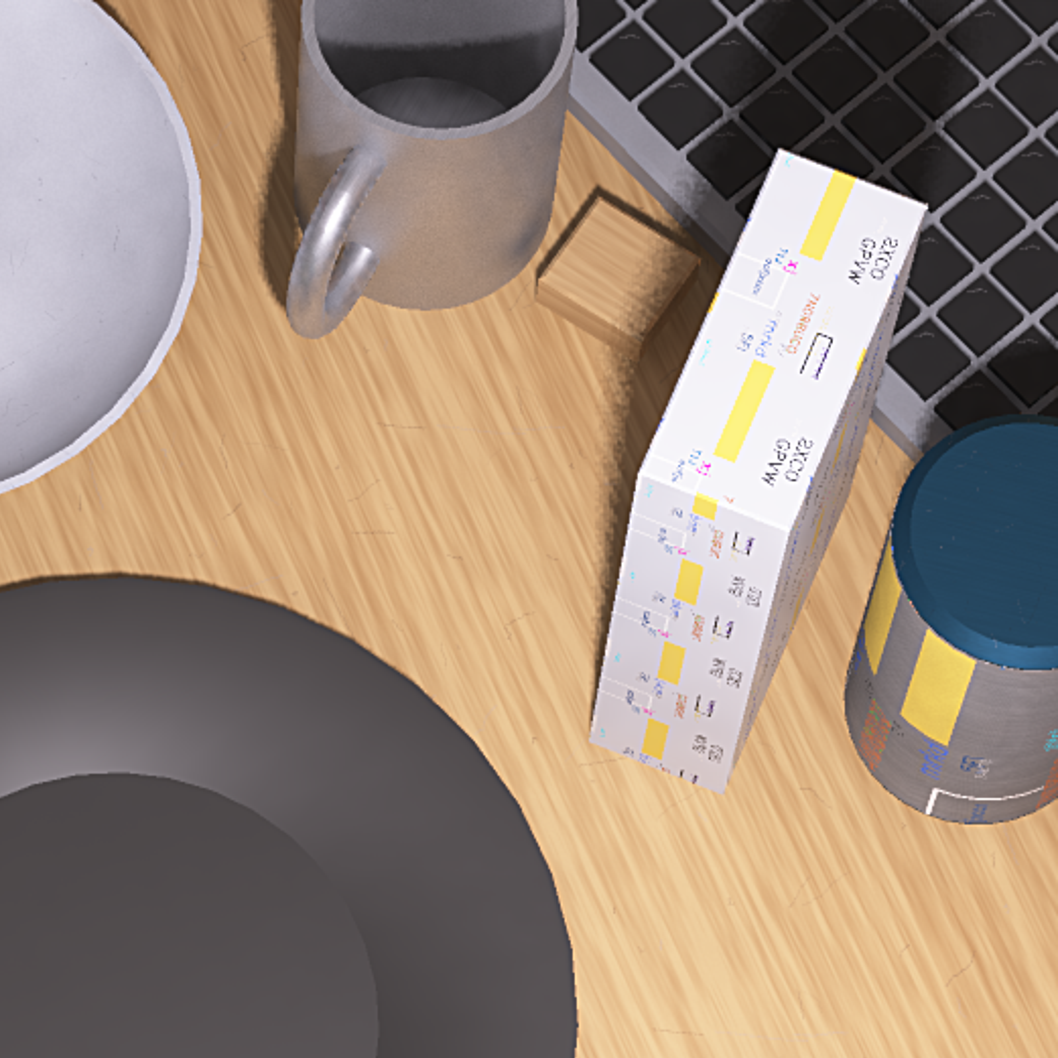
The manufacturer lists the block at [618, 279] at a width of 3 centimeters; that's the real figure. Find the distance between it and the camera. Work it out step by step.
Actual size ≈ 3.0 cm, as given
Edge pixels: (564, 246), (673, 313)
Size in pixels = sqrt((673 - 564)^2 + (313 - 246)^2) = 128 px
Focal length ≈ 6310 px
Distance = focal length * actual size / size in pixels = 6310 * 3.0 / 128 = 147.9 cm
